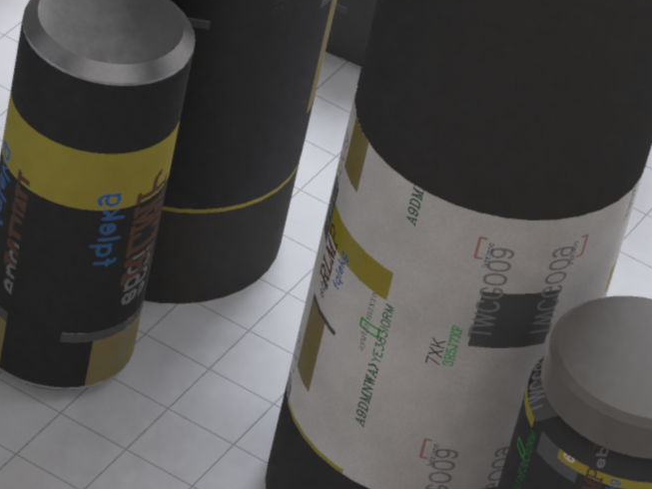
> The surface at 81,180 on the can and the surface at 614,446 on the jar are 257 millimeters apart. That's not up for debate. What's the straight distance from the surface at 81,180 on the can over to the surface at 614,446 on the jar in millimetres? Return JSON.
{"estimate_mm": 257}
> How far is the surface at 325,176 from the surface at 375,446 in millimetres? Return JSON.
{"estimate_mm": 260}
